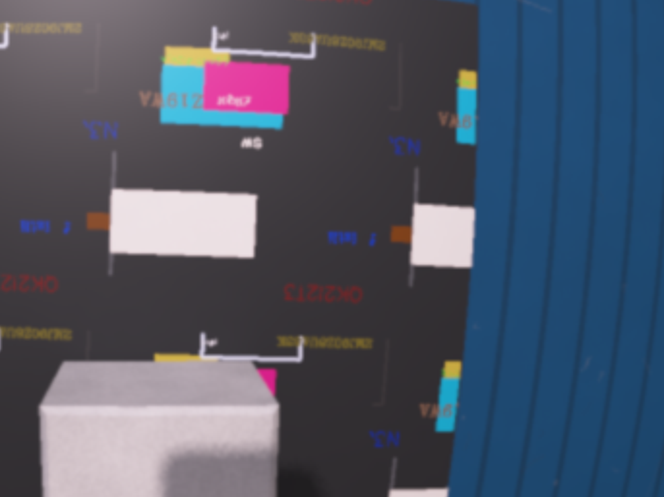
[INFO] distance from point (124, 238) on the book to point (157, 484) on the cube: 6.4 cm.
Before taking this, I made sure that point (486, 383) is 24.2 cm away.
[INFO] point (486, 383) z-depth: 24.2 cm.
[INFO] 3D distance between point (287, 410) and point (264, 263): 3.7 cm.
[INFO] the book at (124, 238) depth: 17.9 cm.
